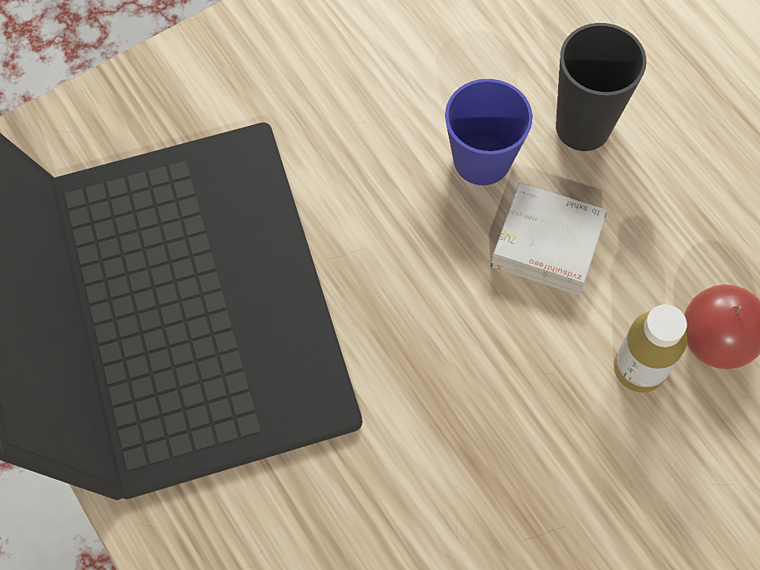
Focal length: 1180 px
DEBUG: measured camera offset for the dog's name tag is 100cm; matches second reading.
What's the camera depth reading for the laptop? Maybe 100cm.
